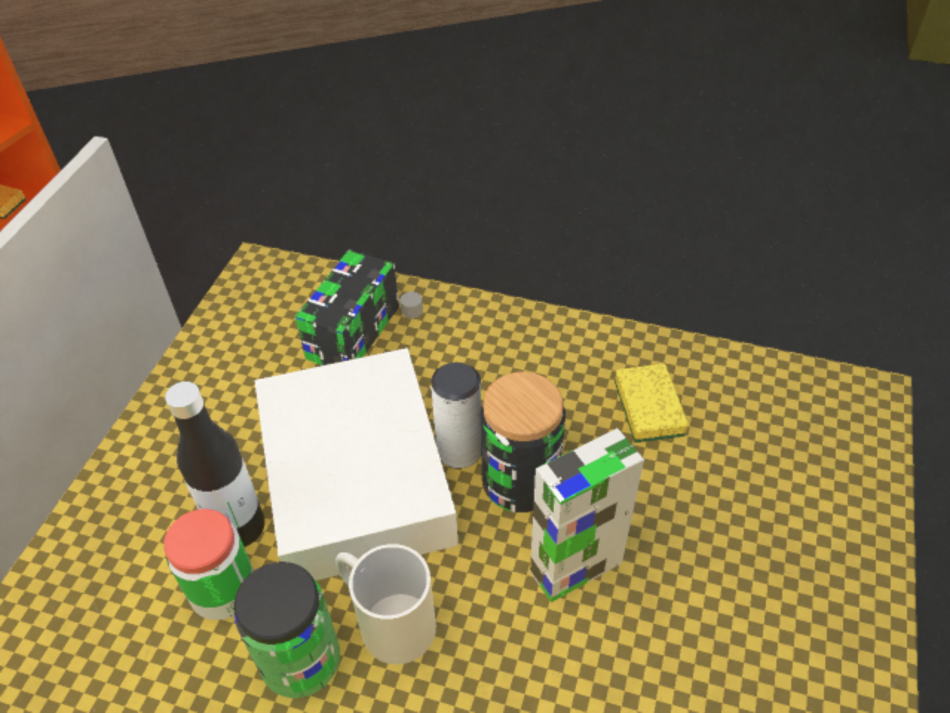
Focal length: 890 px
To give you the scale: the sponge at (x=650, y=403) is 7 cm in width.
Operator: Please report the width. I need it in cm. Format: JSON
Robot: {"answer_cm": 7}
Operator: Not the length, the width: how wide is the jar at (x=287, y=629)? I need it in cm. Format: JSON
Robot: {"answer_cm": 7.9}
